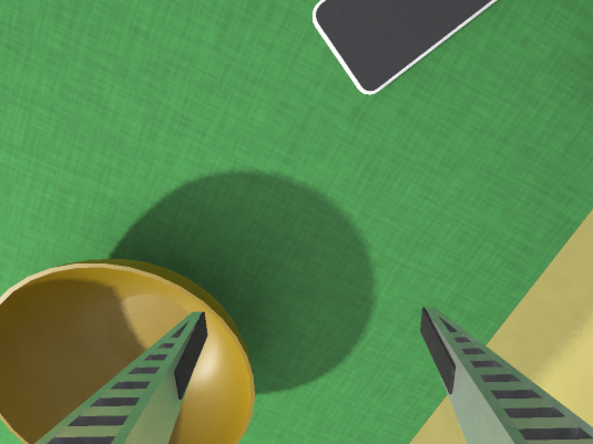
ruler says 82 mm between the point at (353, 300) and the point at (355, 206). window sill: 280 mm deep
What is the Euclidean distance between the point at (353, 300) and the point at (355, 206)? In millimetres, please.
82 mm
